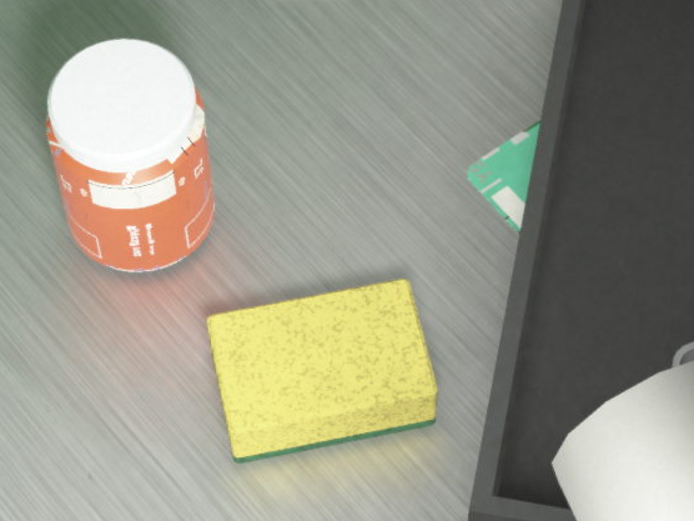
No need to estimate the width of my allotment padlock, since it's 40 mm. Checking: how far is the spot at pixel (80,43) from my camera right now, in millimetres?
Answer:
Roughly 1181 mm.
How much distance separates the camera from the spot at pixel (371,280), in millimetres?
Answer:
Roughly 1101 mm.
